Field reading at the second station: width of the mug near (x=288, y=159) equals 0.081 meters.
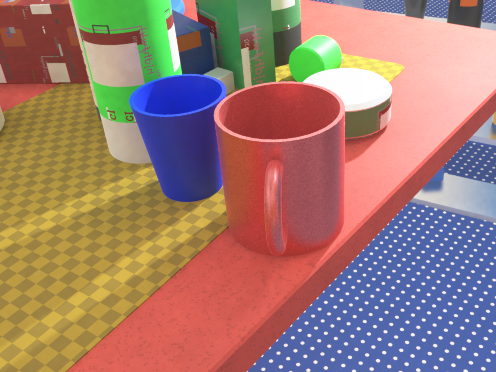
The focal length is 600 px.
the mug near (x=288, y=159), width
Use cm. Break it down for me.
Physical size ≈ 8.1 cm (given)
So the width is 8.1 cm.
